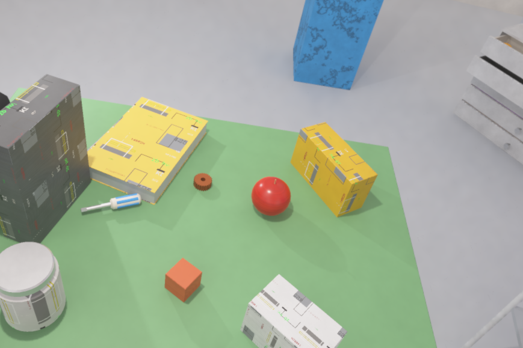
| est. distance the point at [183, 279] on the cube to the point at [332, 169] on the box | 34.8 centimeters |
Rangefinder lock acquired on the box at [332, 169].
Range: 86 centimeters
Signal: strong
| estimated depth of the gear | 88.5 centimeters |
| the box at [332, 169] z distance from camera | 86 centimeters |
